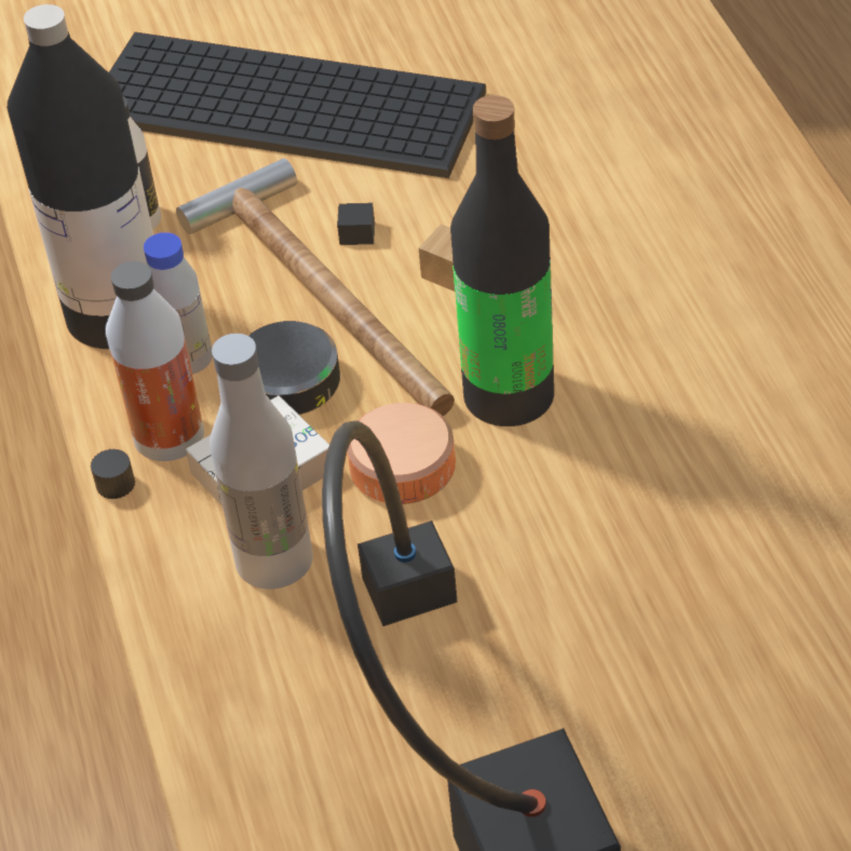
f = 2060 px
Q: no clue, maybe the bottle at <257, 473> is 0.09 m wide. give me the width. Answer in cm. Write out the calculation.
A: Depth ~ 148.3 cm
Edge pixels: (214, 468), (295, 454)
Span in the image = sqrt((295 - 214)**2 + (468 - 454)**2) = 82 px
Actual span = depth * span in the image / focal length = 148.3 * 82 / 2060 = 5.9 cm
